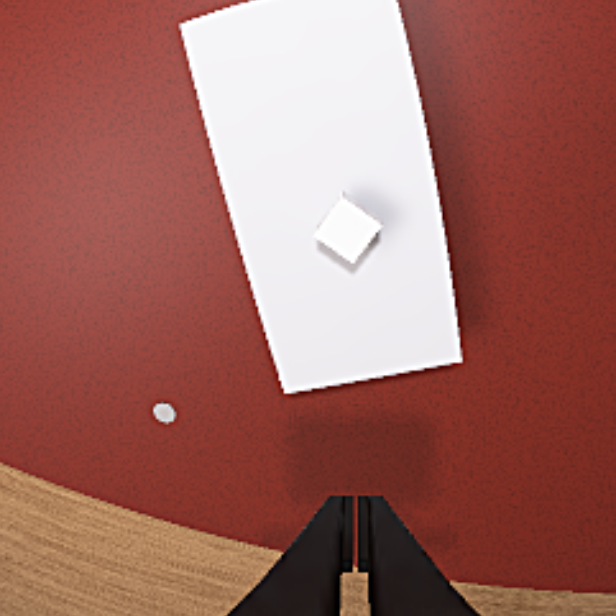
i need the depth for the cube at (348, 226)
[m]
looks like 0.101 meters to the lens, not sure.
0.265 meters, roughly.

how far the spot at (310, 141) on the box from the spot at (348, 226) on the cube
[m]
I get 0.058 meters.

